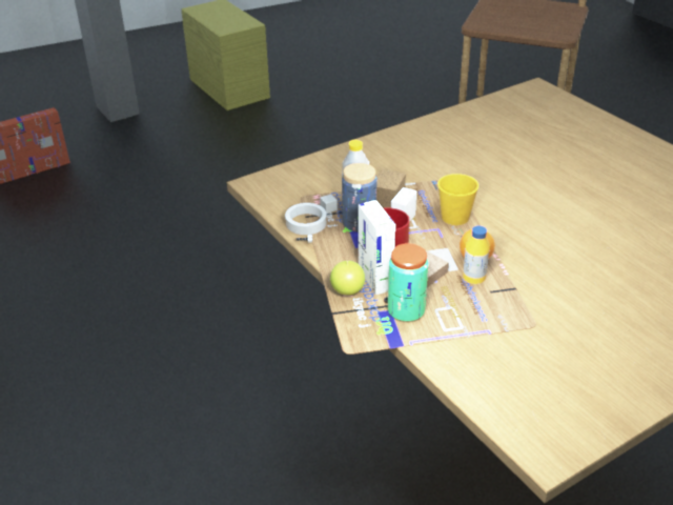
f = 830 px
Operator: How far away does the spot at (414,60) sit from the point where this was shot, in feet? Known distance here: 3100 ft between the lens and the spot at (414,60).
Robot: 3100 ft can't be right. It looks like about 13.4 ft.
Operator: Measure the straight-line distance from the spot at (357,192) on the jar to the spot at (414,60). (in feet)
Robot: Close to 8 ft.
